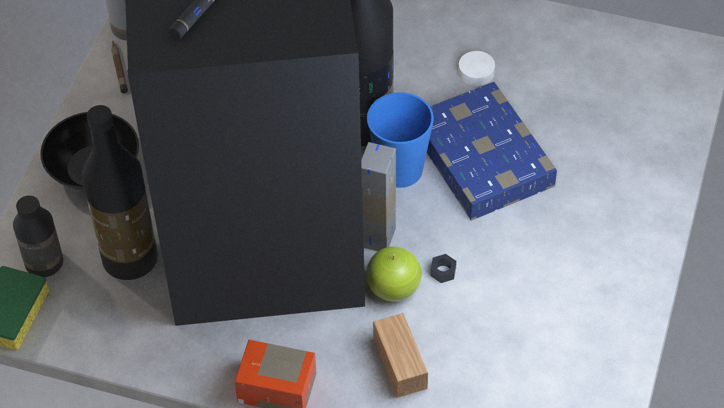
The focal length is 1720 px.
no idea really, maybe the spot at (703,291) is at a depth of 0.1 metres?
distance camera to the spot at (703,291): 3.24 metres
